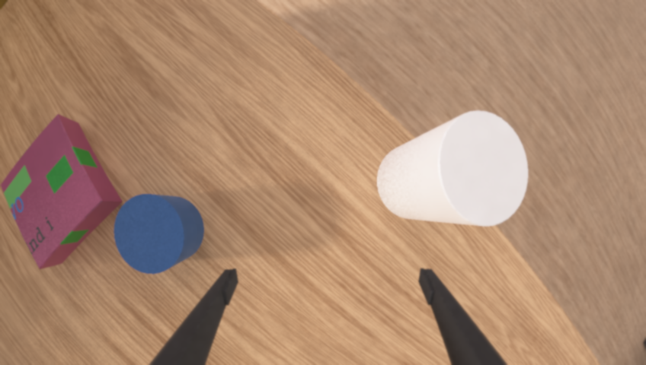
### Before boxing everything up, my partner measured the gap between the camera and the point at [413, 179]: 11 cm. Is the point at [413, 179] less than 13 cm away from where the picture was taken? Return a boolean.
true

